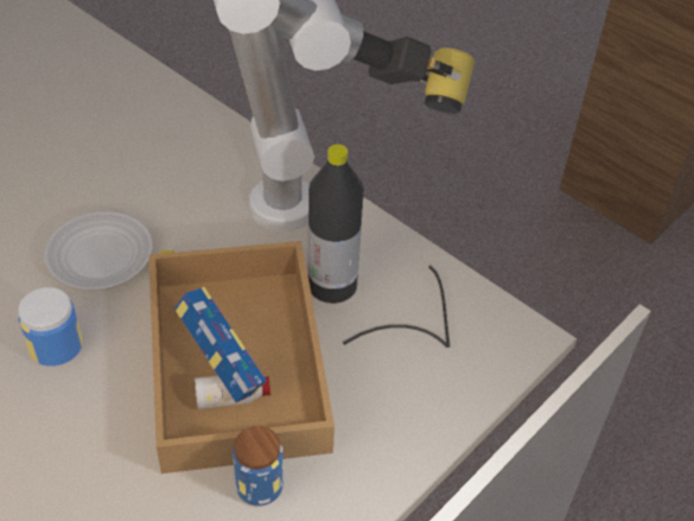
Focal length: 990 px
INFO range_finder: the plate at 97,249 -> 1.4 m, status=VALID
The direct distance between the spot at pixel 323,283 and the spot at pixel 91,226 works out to 0.36 m.
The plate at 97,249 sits 1.4 m from the camera.
